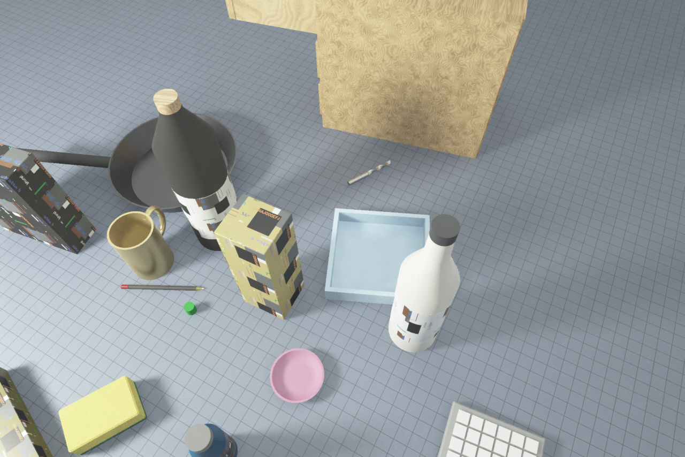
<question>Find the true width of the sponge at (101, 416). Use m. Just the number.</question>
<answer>0.068</answer>
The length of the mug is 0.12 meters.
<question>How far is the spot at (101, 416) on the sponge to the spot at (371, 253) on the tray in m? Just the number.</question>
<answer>0.476</answer>
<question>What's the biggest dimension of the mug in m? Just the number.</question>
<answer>0.12</answer>
